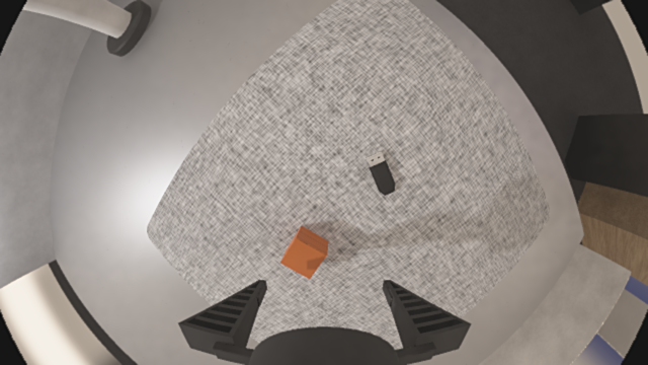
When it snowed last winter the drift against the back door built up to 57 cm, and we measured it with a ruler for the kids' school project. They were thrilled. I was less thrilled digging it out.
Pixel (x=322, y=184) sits 19.2 cm from the camera.
